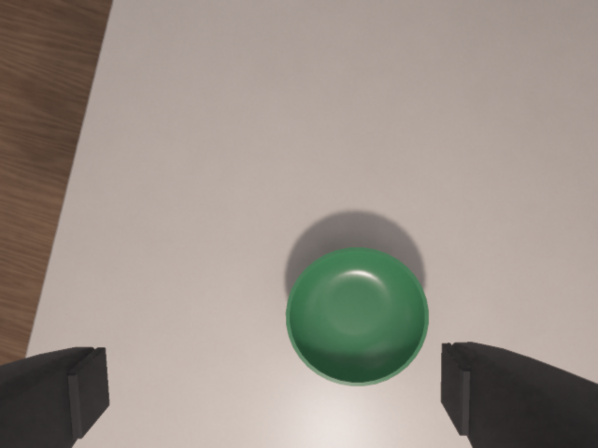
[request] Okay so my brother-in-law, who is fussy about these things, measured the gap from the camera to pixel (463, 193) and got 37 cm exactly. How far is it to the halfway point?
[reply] 18.5 cm
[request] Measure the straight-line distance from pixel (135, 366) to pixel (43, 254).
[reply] 76.8 cm
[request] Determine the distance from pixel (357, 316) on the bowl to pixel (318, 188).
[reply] 10.7 cm
